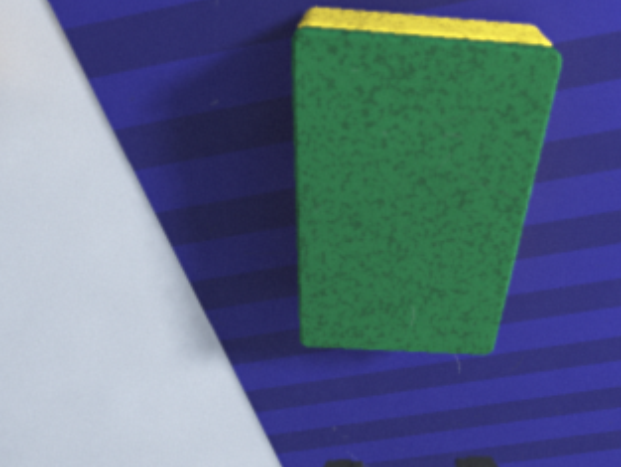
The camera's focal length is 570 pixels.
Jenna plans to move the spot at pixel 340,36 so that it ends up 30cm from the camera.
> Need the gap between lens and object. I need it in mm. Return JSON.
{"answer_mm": 128}
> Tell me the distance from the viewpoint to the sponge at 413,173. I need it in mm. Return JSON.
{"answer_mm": 142}
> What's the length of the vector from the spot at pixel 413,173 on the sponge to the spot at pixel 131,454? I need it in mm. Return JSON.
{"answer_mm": 193}
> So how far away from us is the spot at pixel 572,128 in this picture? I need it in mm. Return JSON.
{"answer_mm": 157}
